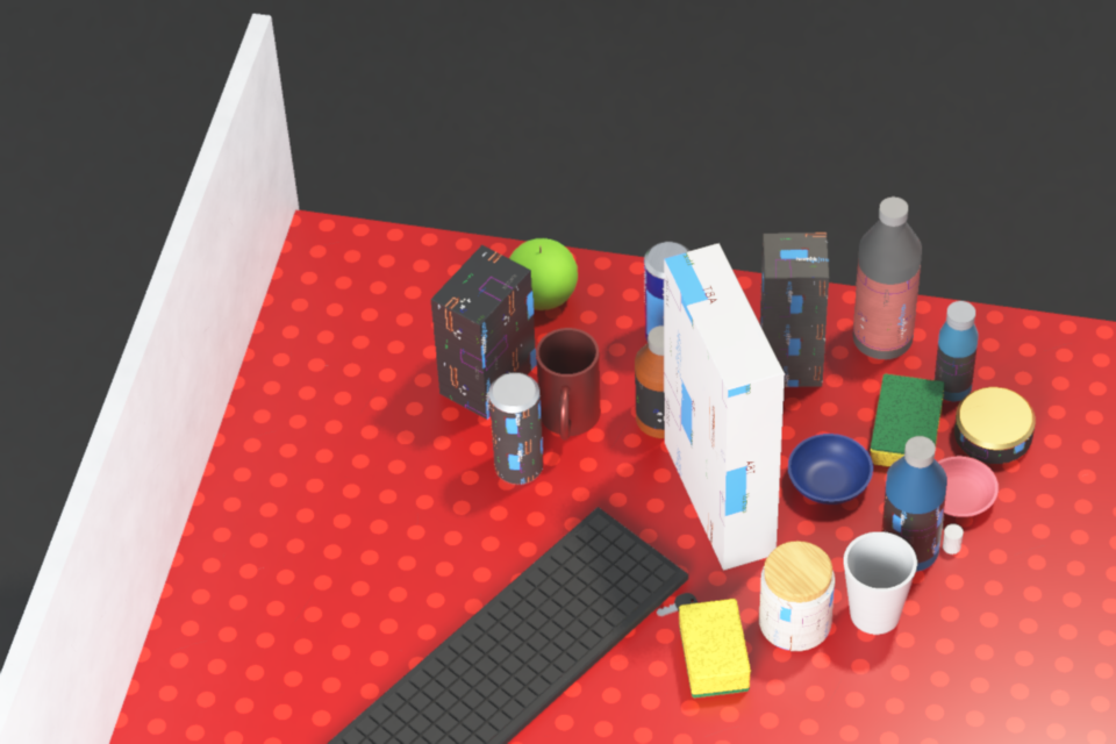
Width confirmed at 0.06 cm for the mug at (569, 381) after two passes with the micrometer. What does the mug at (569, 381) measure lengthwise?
Around 0.12 m
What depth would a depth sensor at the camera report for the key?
Around 3.13 m
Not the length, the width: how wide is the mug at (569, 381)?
I think there's been a mix-up: it looks like 0.06 m, not 0.06 cm.
